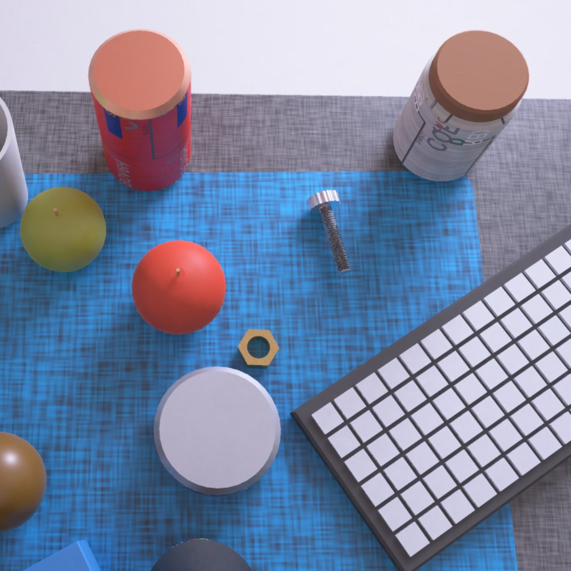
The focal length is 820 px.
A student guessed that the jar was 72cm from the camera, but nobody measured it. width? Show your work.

Distance from the camera ~ 55.6 cm
Edge pixels: (416, 84), (503, 127)
Size in pixels = sqrt((503 - 416)**2 + (127 - 84)**2) = 97 px
Actual size = distance from the camera * size in pixels / focal length = 55.6 * 97 / 820 = 6.6 cm
